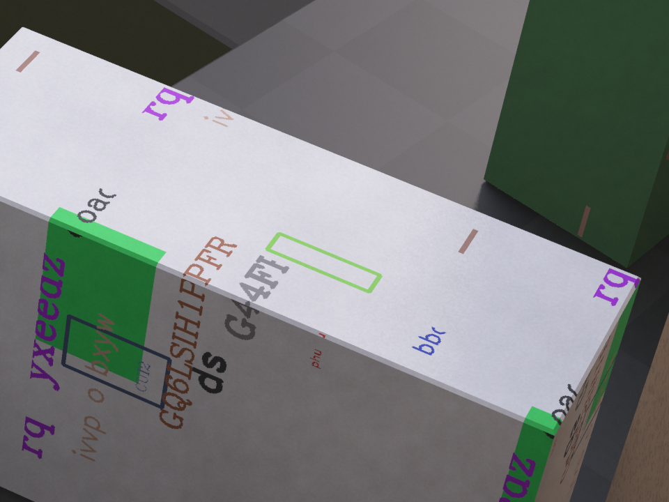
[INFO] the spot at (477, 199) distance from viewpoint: 75.5 cm
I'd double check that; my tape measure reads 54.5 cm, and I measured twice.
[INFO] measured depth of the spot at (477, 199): 54.5 cm
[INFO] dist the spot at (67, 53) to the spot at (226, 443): 7.7 cm
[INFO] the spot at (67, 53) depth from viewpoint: 45 cm
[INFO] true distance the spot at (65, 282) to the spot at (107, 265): 1 cm
